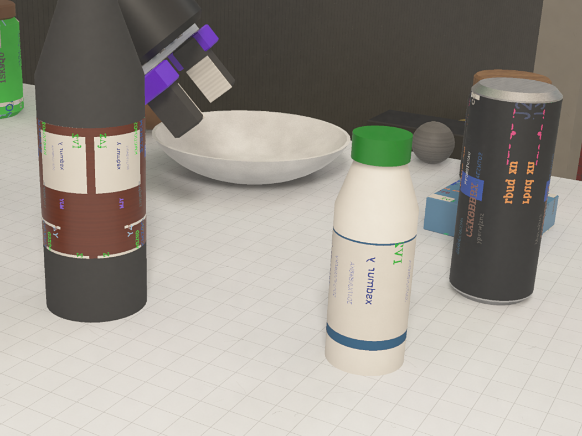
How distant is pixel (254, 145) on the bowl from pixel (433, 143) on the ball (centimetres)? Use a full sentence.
The straight-line distance between pixel (433, 143) on the ball and pixel (254, 145) on the bowl is 16.8cm.
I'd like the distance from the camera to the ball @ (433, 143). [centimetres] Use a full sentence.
The depth of the ball @ (433, 143) is 82.8cm.
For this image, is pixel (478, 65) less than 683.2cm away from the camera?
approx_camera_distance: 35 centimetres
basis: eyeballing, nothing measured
yes
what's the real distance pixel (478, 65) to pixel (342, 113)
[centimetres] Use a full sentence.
Measured in 3D, the distance from pixel (478, 65) to pixel (342, 113) is 104.3cm.
